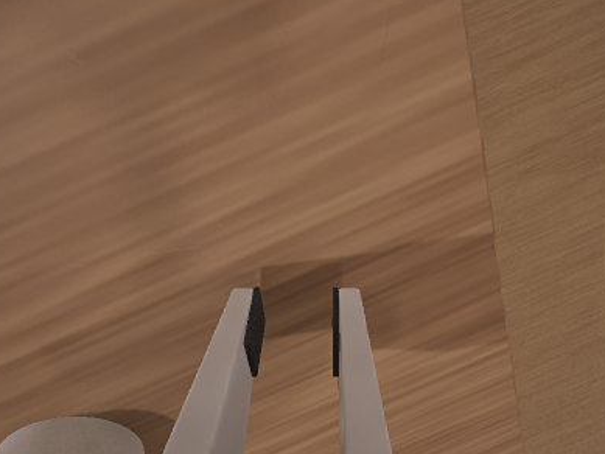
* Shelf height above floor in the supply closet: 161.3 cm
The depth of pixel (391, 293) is 14.4 cm.
